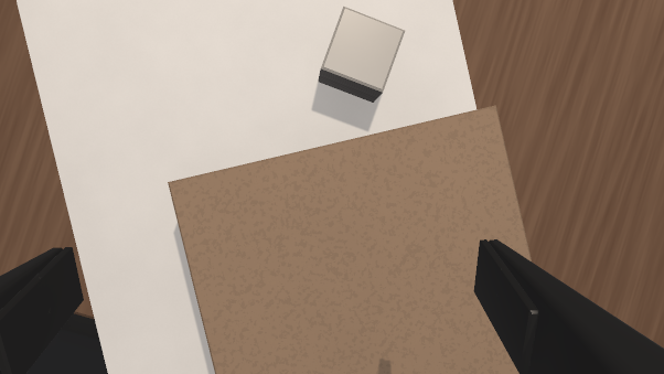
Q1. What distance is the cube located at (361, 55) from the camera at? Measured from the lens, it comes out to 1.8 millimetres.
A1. That 1.8 millimetres doesn't fit this picture. I'd estimate 237 millimetres.

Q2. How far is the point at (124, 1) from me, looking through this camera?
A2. 260 millimetres.

